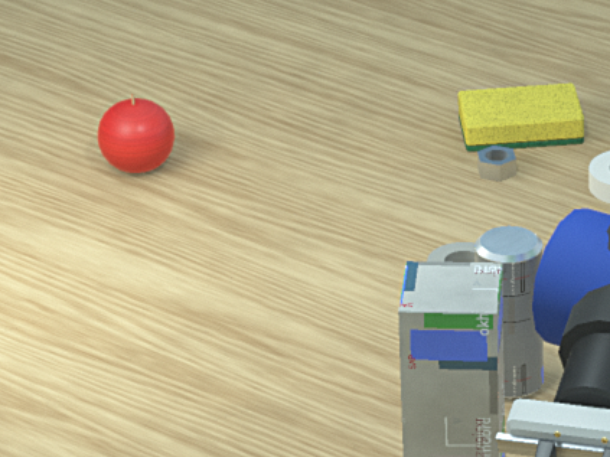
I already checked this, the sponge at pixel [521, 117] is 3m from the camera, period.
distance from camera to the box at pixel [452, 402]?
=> 2.43m
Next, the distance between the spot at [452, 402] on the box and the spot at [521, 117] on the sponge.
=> 0.62m
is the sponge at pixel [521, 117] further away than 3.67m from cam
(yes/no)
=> no
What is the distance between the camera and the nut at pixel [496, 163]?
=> 2.95m
